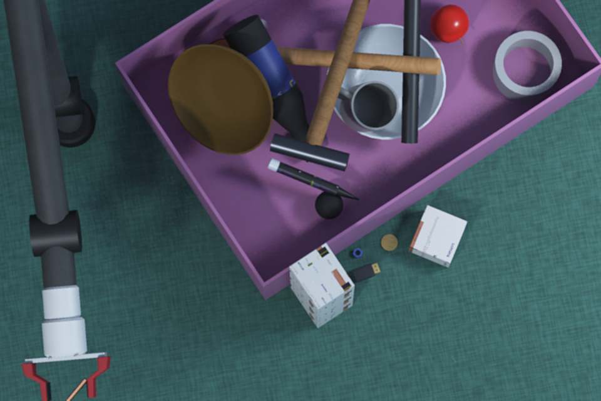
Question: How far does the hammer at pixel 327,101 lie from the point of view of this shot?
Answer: 9.7 feet

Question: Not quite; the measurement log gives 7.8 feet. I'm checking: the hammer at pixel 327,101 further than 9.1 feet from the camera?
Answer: No

